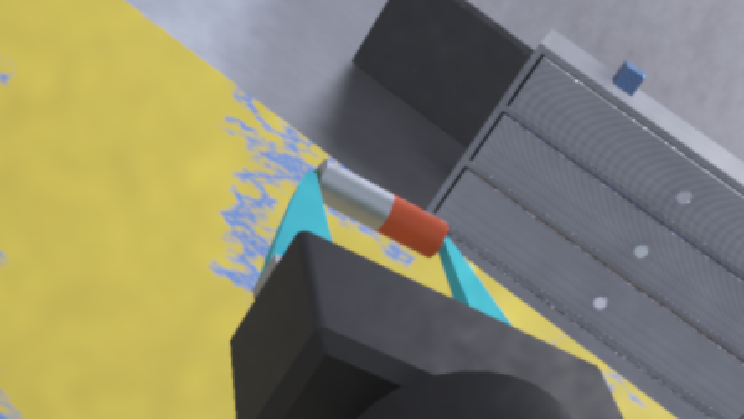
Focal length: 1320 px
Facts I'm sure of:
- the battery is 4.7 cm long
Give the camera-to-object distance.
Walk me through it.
Real span ~ 4.7 cm (your figure)
Opposite edges: (316, 177), (441, 243)
Apparent span = sqrt((441 - 316)**2 + (243 - 177)**2) = 141 px
Depth = focal length * real span / apparent span = 1320 * 4.7 / 141 = 44.0 cm
